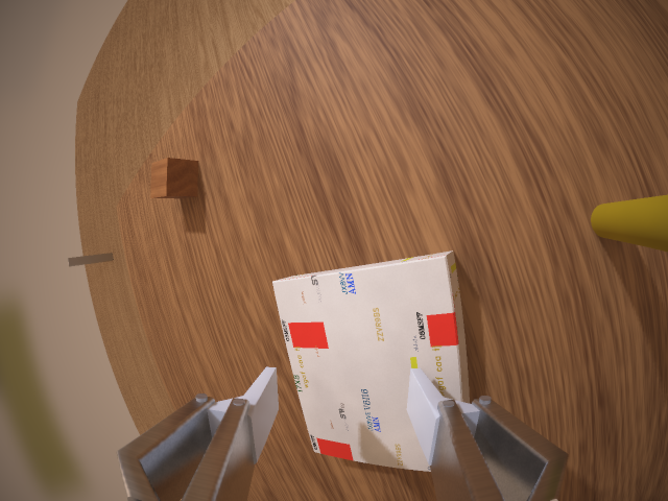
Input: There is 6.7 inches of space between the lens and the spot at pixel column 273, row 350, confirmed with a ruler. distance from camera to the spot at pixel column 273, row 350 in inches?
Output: 6.7 inches
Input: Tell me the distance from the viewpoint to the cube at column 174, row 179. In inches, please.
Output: 7 inches
